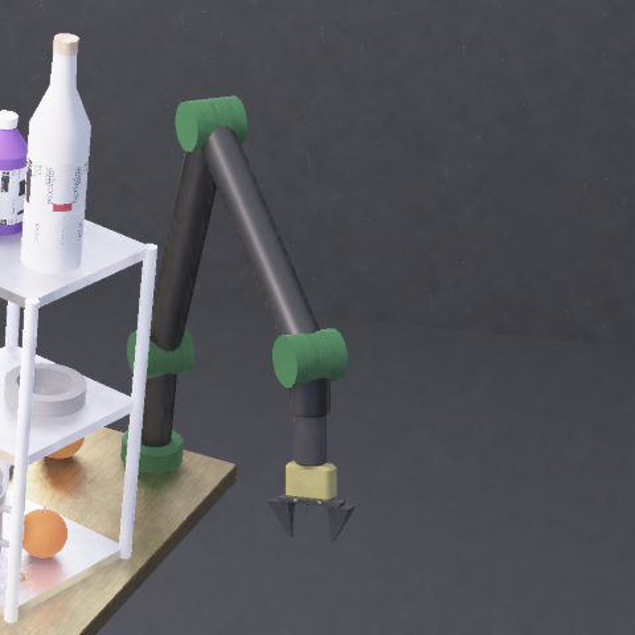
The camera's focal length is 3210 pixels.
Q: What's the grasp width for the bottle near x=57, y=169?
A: 0.07 metres
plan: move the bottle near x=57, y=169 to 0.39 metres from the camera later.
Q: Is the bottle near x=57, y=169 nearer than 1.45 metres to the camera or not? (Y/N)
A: N
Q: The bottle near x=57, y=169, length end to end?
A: 0.31 metres
